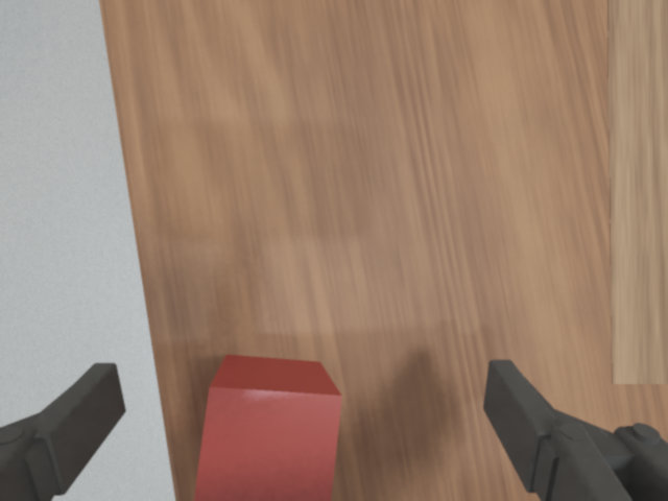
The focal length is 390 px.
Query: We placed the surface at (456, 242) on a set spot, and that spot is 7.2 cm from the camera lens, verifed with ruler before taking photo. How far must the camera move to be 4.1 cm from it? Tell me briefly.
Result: That would be 3.1 cm.
